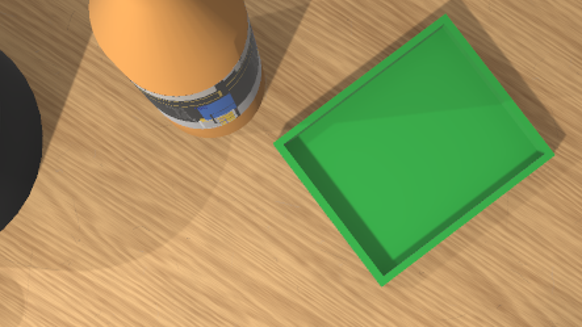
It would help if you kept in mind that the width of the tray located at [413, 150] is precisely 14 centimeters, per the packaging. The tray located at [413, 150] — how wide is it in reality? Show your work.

True size ≈ 14.0 cm (your figure)
So the width is 14.0 cm.
